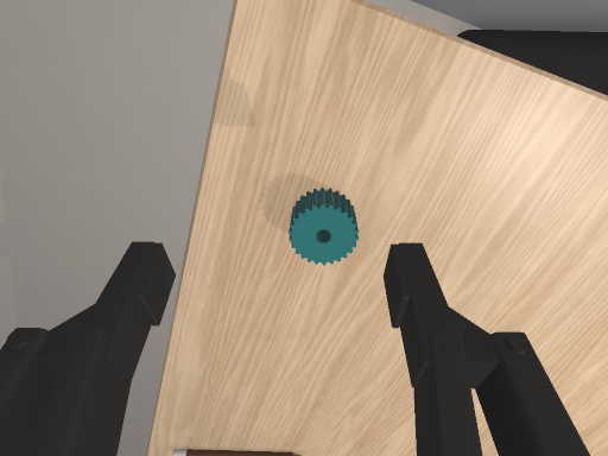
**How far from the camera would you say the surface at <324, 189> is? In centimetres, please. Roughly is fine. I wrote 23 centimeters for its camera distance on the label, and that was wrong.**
18

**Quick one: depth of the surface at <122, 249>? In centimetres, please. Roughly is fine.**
105

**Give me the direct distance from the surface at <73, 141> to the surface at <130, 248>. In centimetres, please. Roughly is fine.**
98

